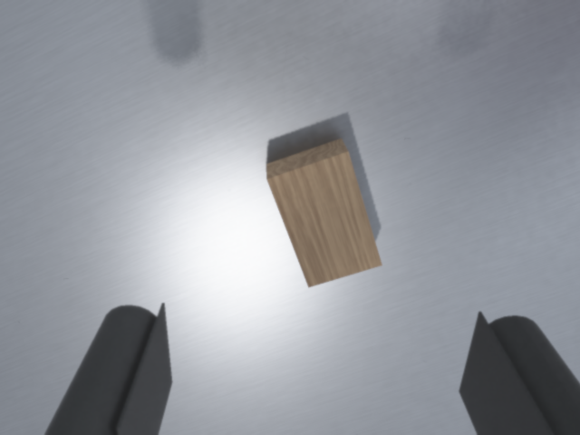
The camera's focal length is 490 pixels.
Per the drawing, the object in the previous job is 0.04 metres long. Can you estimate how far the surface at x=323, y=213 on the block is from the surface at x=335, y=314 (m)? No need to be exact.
Approx. 0.06 metres
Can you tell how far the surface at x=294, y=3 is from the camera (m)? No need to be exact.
Approx. 0.16 metres
